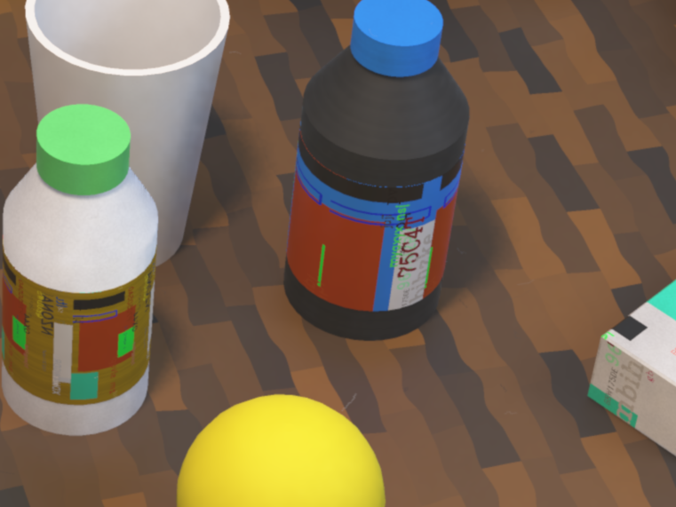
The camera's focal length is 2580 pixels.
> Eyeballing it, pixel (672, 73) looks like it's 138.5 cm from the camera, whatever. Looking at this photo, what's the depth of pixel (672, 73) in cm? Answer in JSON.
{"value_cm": 106.3}
